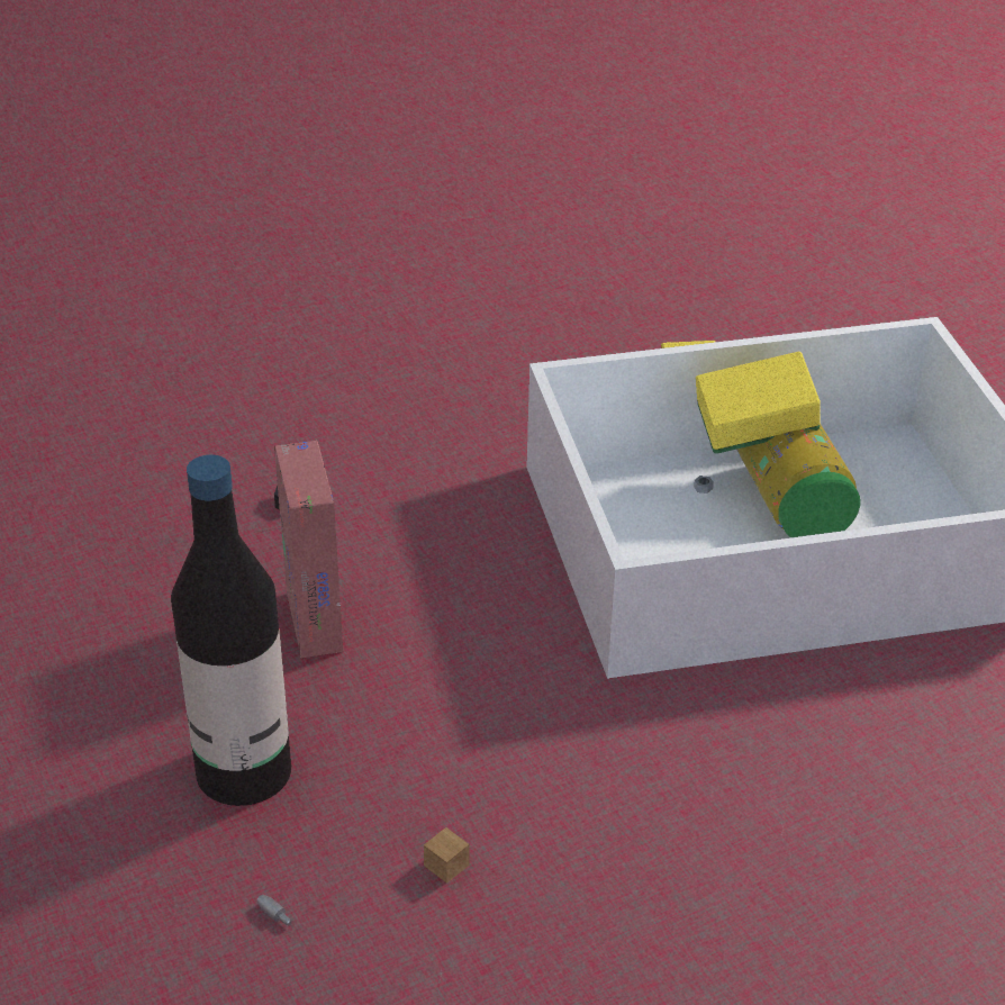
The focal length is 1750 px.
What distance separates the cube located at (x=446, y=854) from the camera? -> Approx. 1.3 m
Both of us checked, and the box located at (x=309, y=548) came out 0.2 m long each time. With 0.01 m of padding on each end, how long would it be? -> 0.22 m
